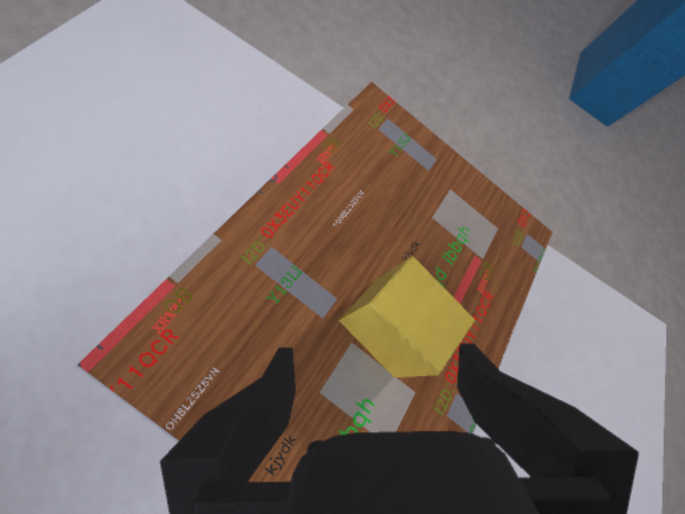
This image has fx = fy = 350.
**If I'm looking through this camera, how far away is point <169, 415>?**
8.7in

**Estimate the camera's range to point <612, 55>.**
74.1in

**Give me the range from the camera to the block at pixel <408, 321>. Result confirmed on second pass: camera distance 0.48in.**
About 8.8in, going by the photo. Is 0.48in a typo?

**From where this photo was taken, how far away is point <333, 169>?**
12.7in

